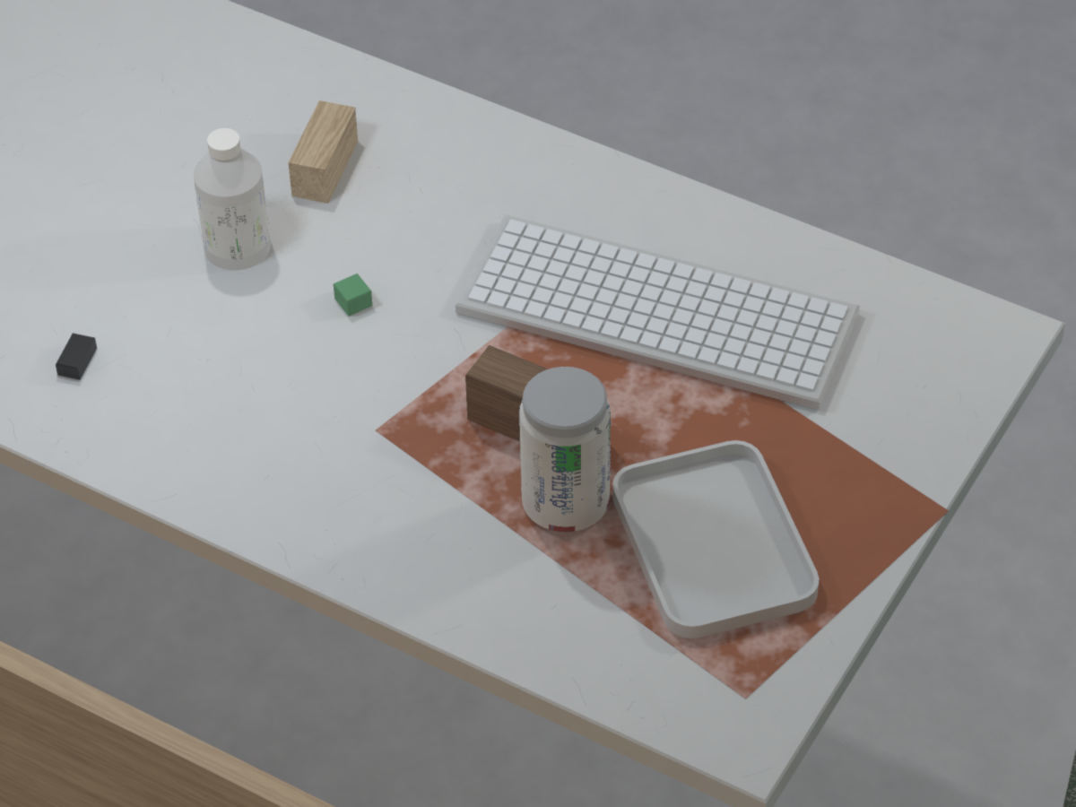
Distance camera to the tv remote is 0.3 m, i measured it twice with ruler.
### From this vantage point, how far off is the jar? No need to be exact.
2.4 m

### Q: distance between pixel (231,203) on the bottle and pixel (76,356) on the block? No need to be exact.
0.2 m

